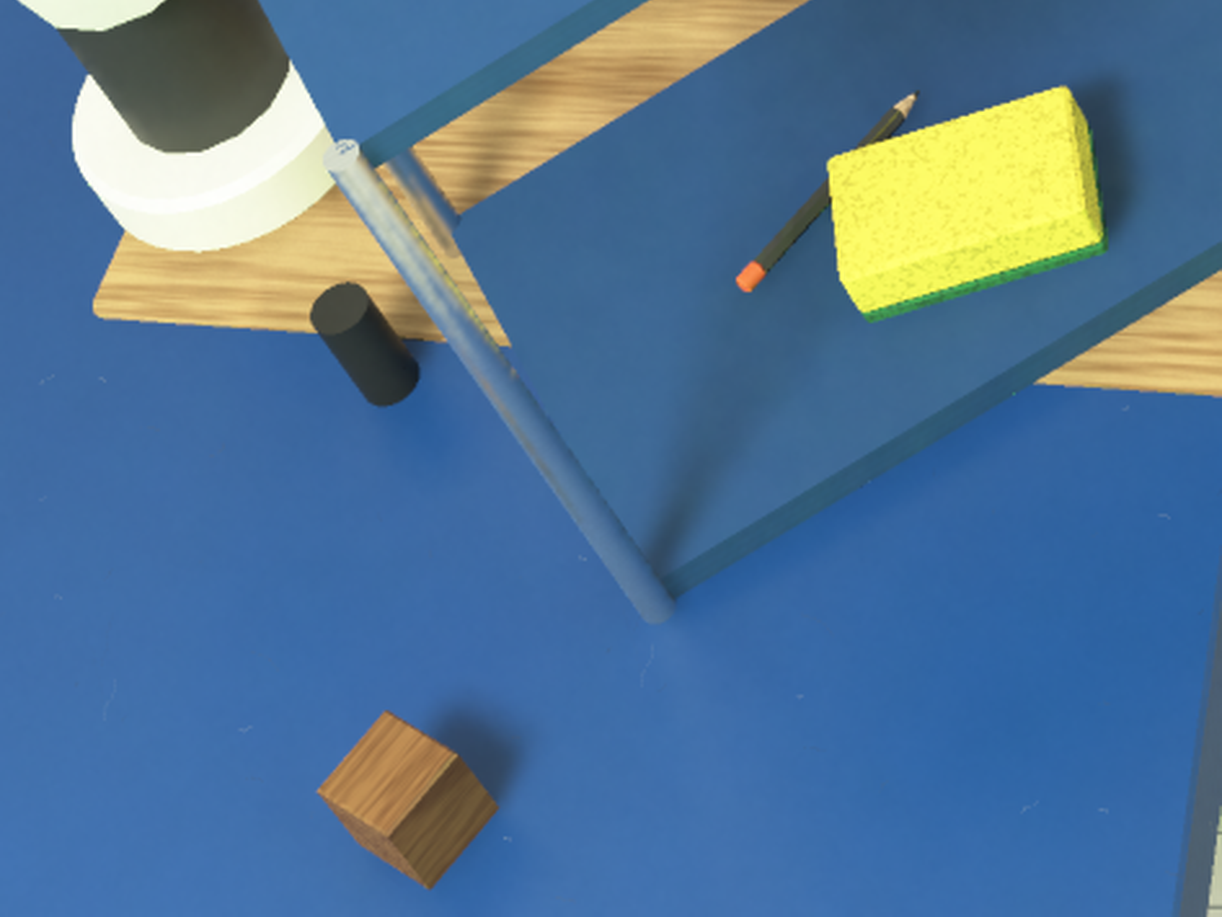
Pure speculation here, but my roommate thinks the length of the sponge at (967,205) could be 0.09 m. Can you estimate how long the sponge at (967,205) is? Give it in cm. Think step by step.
Distance from the camera: about 219.5 cm
Edges: (837, 242), (1097, 165)
Apparent size = sqrt((1097 - 837)^2 + (242 - 165)^2) = 271 px
Focal length: about 5820 px
Real size = distance from the camera * apparent size / focal length = 219.5 * 271 / 5820 = 10.2 cm
